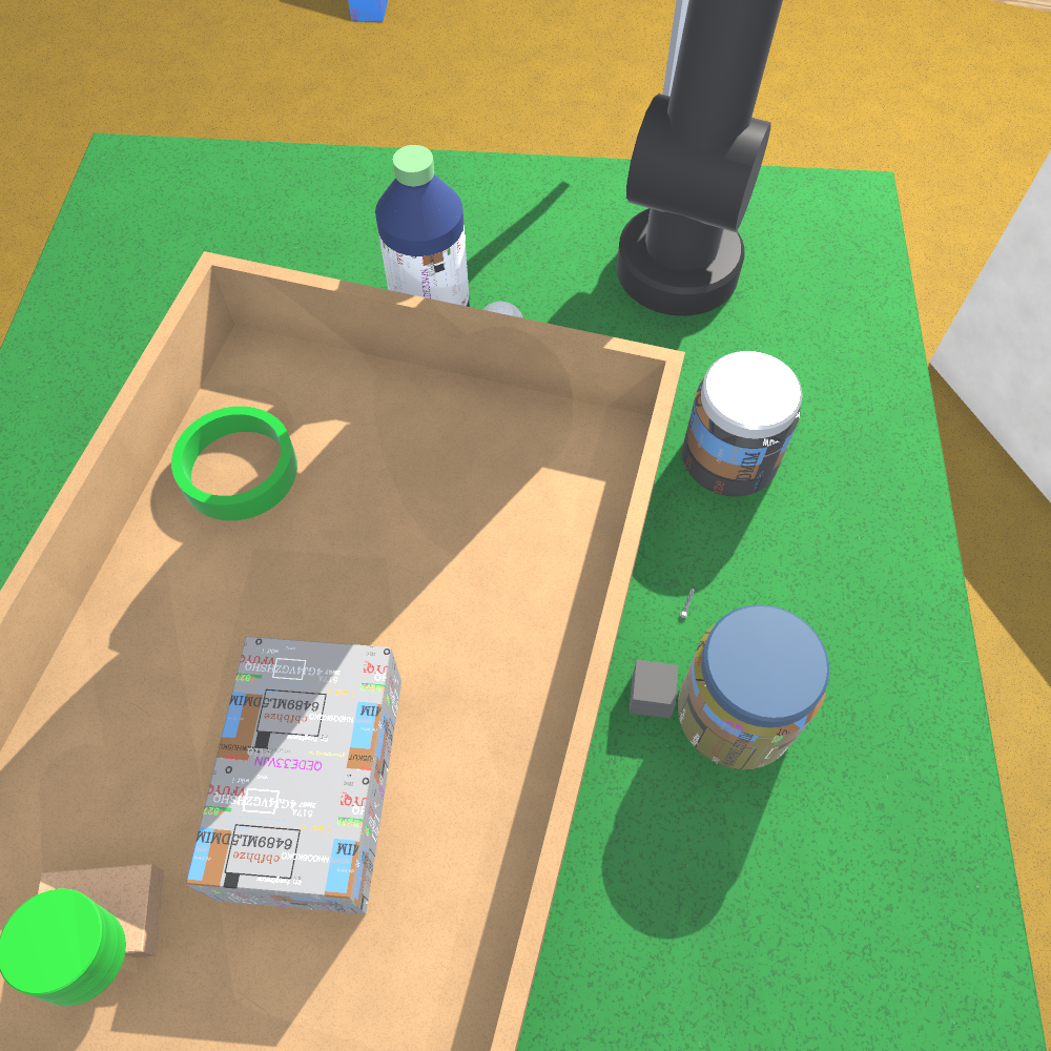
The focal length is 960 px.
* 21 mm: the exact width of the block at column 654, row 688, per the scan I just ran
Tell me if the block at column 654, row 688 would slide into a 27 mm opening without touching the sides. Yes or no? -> yes
